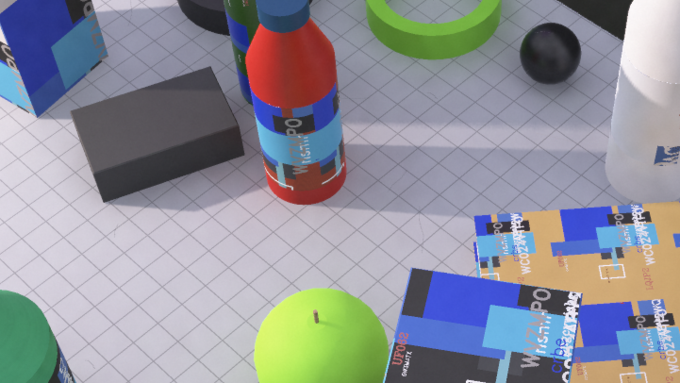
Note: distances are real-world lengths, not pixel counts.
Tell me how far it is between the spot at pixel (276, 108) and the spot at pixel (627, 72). 21.1 cm.
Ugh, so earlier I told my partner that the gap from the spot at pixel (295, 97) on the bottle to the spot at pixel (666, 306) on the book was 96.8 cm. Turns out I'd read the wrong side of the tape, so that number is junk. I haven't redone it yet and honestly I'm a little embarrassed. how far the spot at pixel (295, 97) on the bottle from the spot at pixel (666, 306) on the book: 25.2 cm.
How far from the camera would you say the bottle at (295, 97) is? 76.9 cm.
